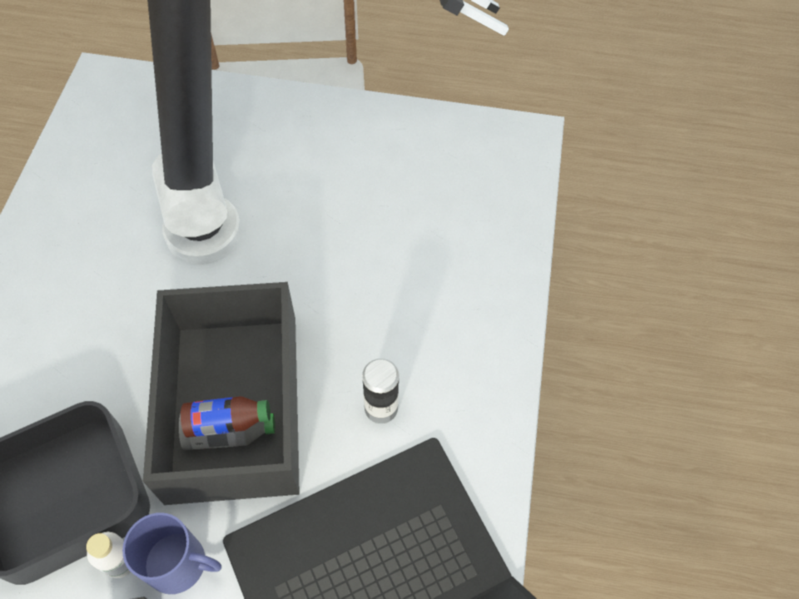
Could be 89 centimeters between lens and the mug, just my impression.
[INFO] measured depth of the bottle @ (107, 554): 107 centimeters
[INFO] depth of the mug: 115.5 centimeters
